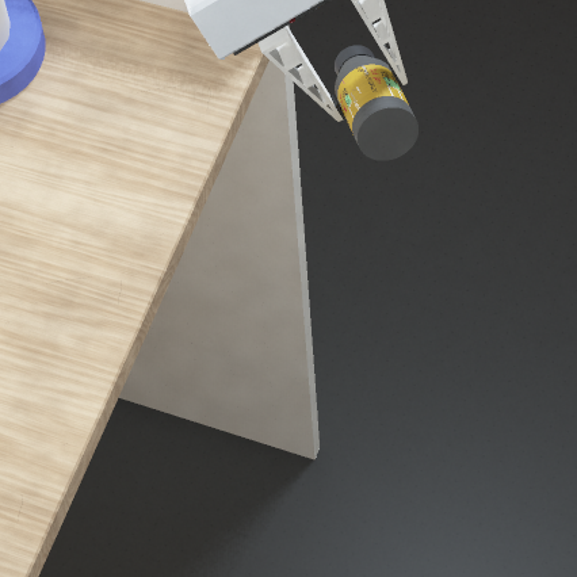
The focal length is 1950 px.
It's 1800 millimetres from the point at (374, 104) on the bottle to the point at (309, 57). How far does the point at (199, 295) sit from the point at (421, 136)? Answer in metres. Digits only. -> 0.73
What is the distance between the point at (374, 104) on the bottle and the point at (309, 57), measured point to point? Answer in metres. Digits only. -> 1.8
